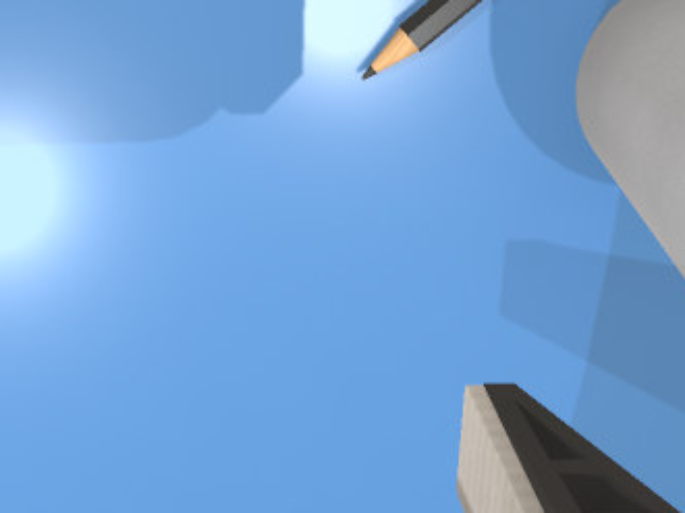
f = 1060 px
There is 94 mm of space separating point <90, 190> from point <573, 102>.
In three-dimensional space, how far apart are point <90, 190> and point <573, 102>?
94 mm.

